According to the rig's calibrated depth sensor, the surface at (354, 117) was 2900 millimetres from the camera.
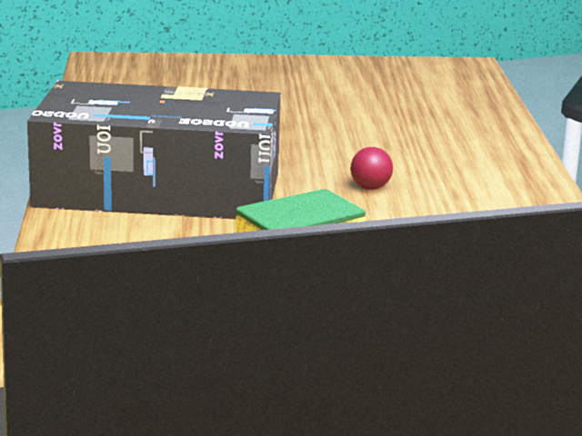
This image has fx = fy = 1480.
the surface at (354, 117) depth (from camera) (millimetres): 2900
